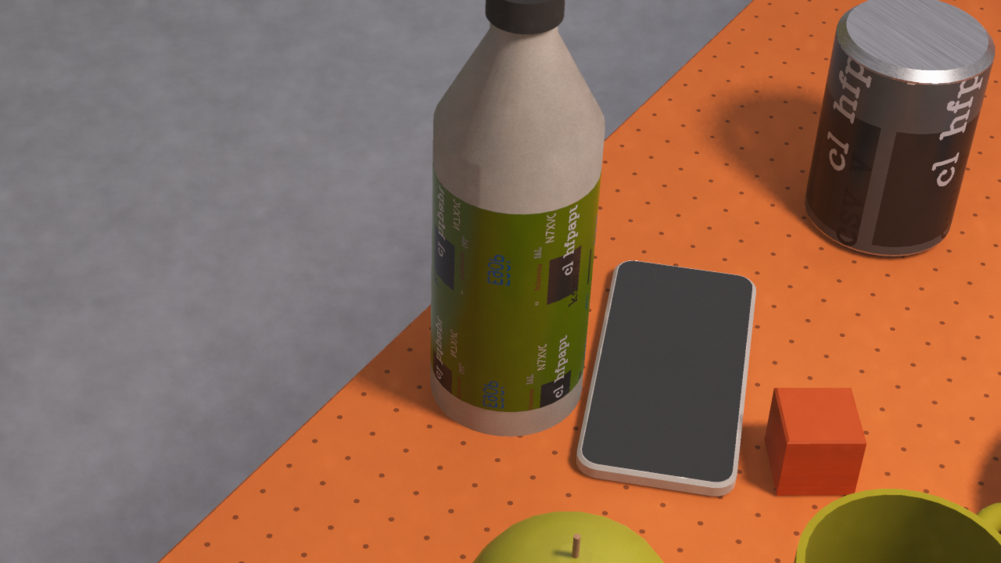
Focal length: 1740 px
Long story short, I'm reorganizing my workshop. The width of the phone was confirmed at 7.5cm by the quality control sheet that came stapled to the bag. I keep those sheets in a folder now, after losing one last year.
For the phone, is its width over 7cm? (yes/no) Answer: Yes.
